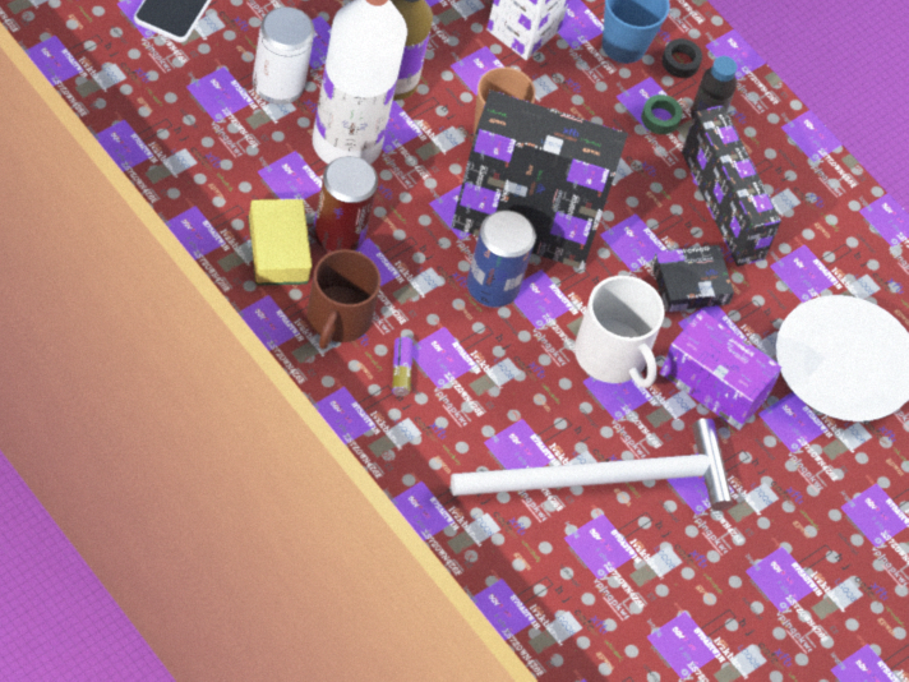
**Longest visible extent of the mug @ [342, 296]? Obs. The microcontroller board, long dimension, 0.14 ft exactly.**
0.4 ft

